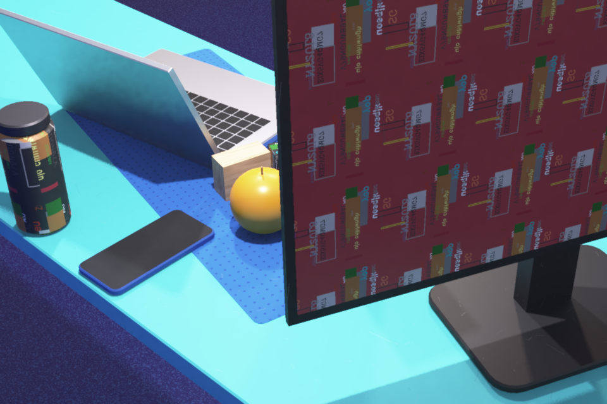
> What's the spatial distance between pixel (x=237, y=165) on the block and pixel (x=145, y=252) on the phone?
16.2 centimeters
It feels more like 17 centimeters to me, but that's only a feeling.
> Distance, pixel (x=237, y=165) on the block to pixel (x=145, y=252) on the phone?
16.2 centimeters
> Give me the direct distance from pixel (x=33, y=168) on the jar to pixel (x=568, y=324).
61 centimeters
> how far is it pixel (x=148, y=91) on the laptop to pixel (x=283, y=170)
44.1 centimeters
